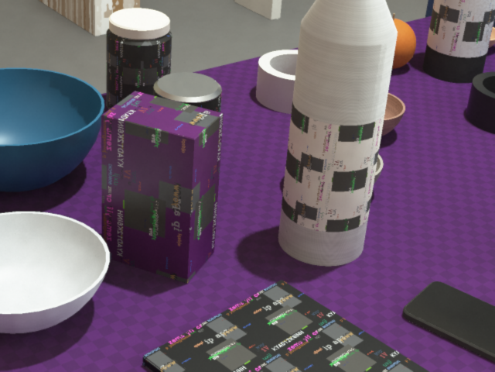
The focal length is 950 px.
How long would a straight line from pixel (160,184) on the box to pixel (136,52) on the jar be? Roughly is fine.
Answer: ~13 inches
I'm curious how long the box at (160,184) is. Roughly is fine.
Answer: ~7 inches
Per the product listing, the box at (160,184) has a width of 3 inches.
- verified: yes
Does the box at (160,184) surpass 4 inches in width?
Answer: no
